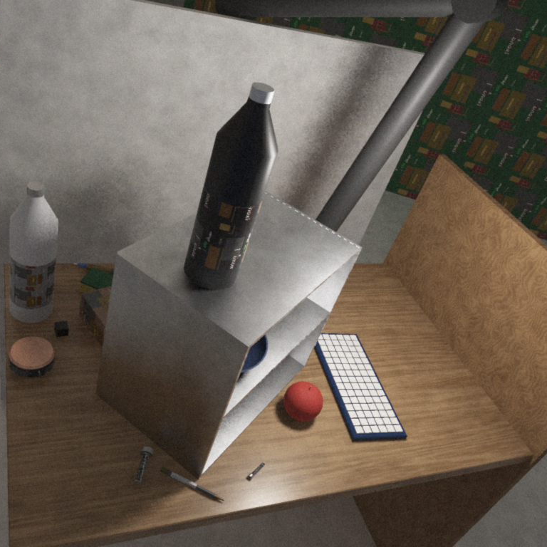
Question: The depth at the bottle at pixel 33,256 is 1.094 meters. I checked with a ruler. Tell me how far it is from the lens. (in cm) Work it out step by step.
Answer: Depth ≈ 109.4 cm (your figure)
Answer: 109.4 cm
